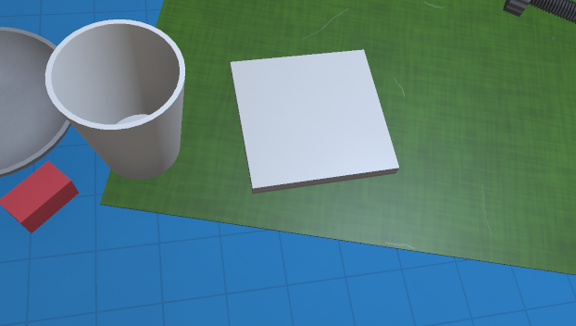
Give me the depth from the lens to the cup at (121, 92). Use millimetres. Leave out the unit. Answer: 363
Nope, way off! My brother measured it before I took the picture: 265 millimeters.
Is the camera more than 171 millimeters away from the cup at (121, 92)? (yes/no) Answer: Yes.
